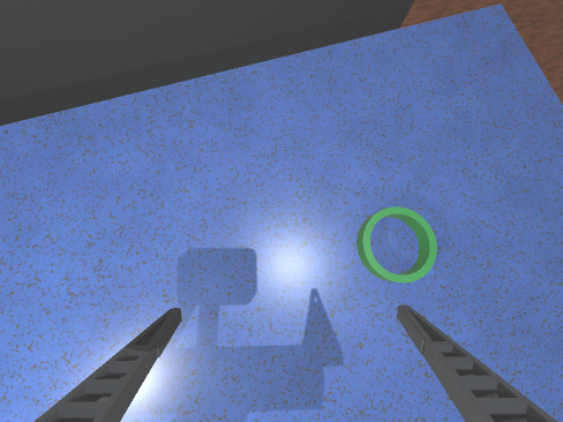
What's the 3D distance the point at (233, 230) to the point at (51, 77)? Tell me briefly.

The Euclidean distance from the point at (233, 230) to the point at (51, 77) measures 51.8 cm.

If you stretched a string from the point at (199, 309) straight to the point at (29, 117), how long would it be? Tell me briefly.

Between the point at (199, 309) and the point at (29, 117), the distance is 63.2 cm.

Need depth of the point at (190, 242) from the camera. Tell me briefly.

Seen from the camera, the point at (190, 242) lies at a depth of 33.6 cm.

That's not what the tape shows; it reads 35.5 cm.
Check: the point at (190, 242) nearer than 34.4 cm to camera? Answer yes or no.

No.

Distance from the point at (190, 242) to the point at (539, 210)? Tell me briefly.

The Euclidean distance from the point at (539, 210) to the point at (190, 242) measures 51.2 cm.

